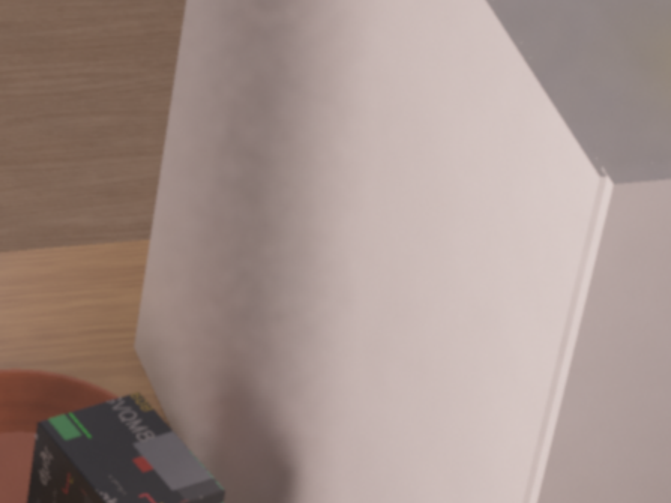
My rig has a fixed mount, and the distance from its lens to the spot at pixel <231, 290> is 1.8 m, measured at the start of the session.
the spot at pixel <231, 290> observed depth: 1.8 m
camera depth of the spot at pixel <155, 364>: 1.9 m
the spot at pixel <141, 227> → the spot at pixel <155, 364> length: 1.3 m
